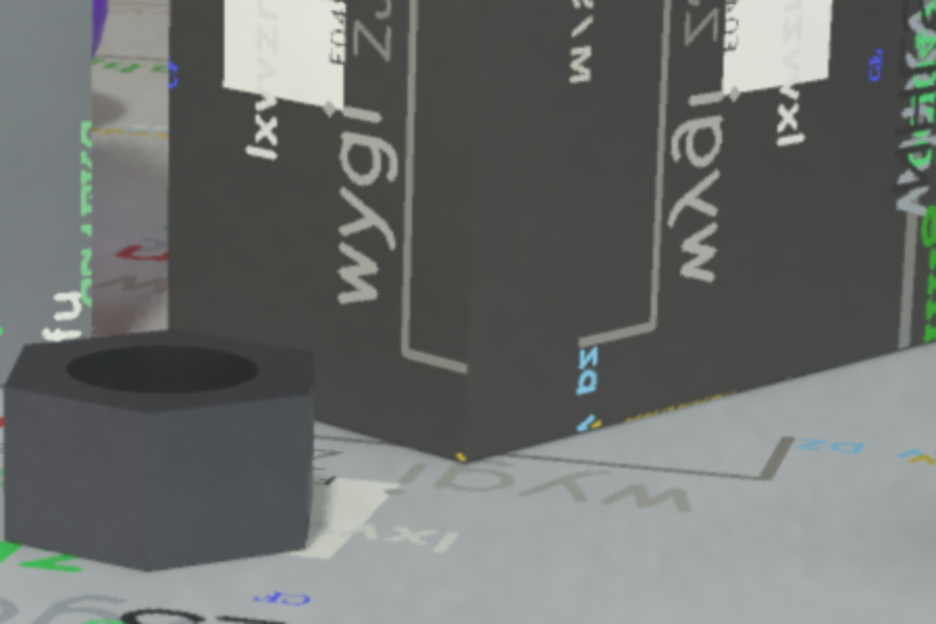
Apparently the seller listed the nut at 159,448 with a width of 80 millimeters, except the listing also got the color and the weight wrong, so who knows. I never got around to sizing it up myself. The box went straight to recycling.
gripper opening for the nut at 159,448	39 millimeters
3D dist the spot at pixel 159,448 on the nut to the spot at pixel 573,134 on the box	88 millimeters
